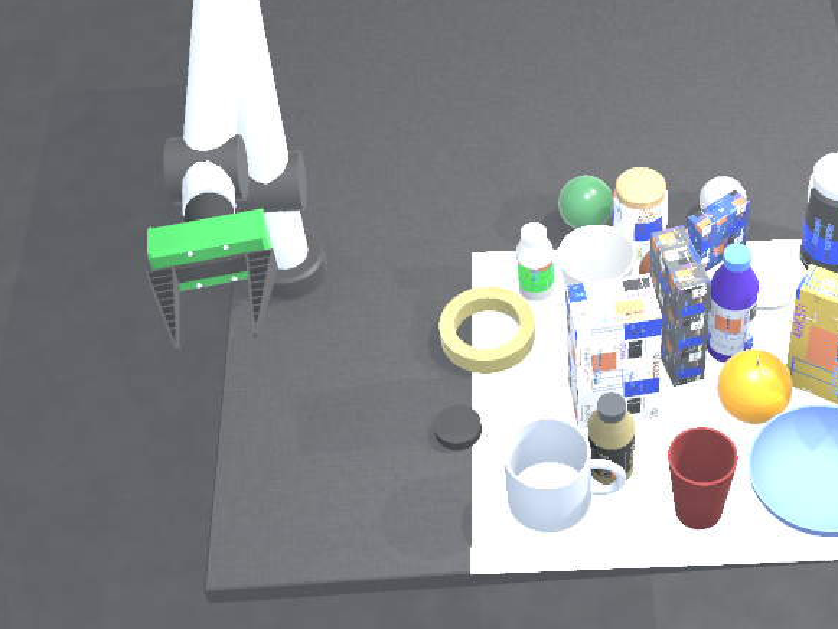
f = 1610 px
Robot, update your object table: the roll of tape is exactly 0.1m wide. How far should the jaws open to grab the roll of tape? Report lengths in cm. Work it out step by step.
Physical size = 10.0 cm (given)
No estimate is needed, so the answer is 10.0 cm.
